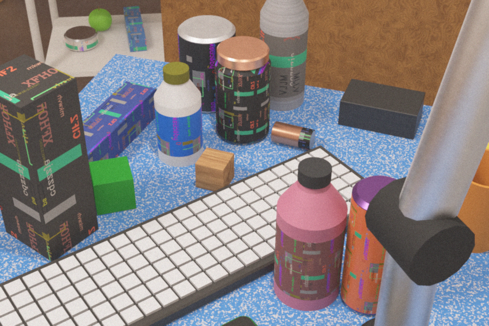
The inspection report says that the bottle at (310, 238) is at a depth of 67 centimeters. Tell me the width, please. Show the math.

Distance ≈ 67.0 cm (your figure)
Endpoints: (275, 232), (344, 235)
Size in pixels = √((344 - 275)² + (235 - 232)²) = 69 px
Focal length ≈ 760 px
True size = distance · size in pixels / focal length = 67.0 · 69 / 760 = 6.1 cm
